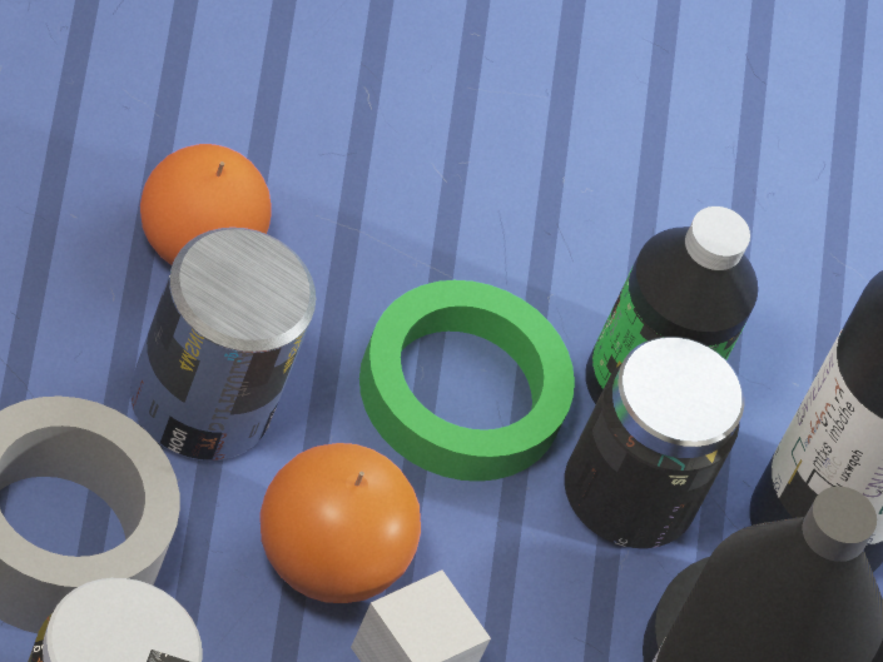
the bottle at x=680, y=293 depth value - 2.77 m
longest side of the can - 0.12 m
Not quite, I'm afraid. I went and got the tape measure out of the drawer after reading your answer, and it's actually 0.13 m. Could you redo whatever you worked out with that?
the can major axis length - 0.13 m
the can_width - 0.08 m
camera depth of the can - 2.83 m
